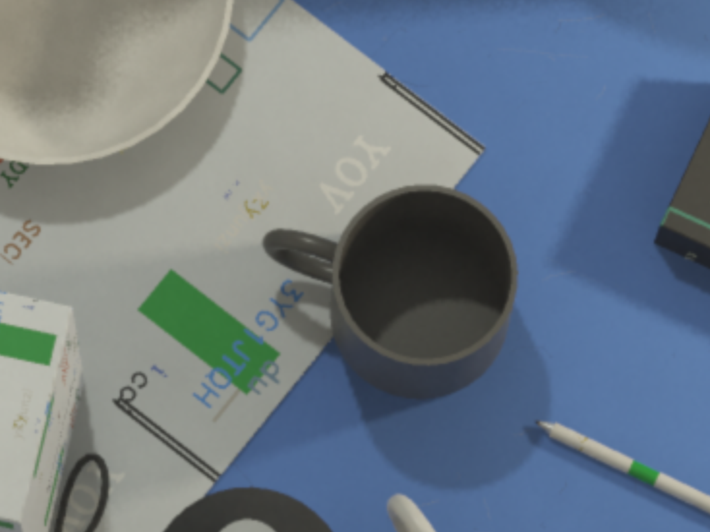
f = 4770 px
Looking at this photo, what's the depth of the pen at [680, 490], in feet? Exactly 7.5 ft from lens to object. 7.5 ft.
